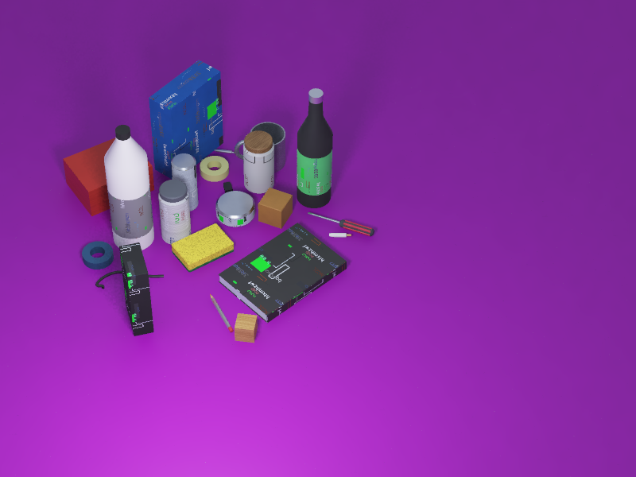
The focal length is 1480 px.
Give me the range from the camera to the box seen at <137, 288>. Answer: That's 9.5 ft.
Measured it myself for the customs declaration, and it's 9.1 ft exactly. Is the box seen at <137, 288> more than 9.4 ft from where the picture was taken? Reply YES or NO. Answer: NO
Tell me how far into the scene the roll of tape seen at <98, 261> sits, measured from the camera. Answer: The camera is 9.8 ft from the roll of tape seen at <98, 261>.
